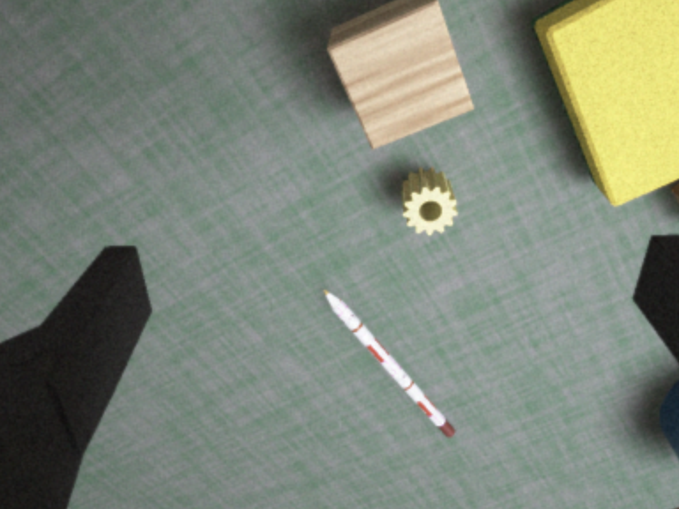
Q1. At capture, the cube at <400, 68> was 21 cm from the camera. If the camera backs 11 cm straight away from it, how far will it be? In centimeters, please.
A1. That comes to 32 cm.

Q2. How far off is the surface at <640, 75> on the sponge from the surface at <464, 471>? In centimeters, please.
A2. It comes to 28.7 cm.

